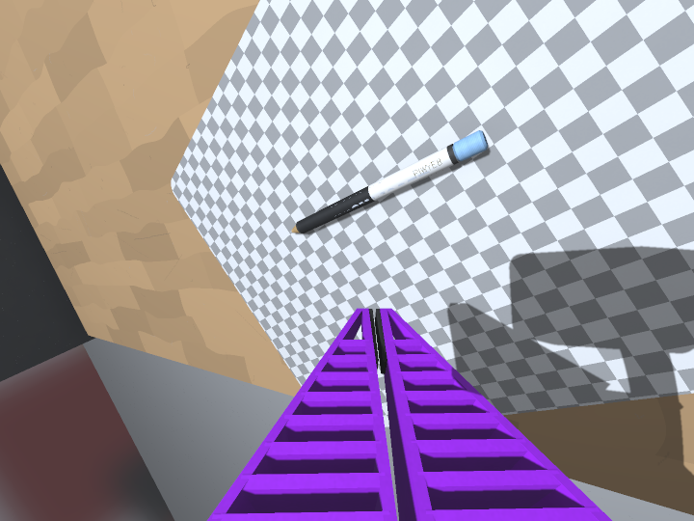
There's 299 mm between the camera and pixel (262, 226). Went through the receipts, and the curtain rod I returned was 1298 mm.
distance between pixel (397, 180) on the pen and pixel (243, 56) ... 174 mm
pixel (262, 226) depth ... 299 mm
